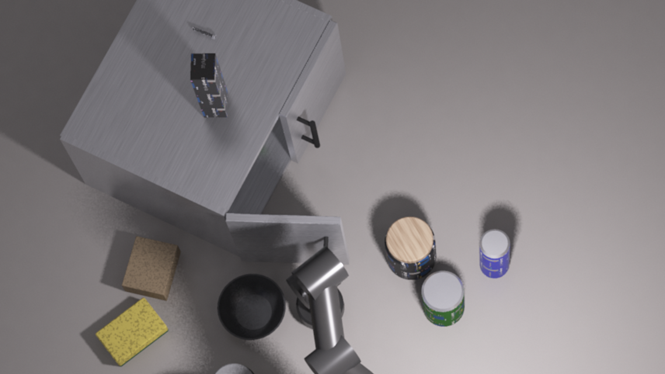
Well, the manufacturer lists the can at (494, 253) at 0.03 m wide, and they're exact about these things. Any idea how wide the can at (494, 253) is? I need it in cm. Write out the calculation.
Physical span: about 3.0 cm, as given
No estimate is needed, so the answer is 3.0 cm.
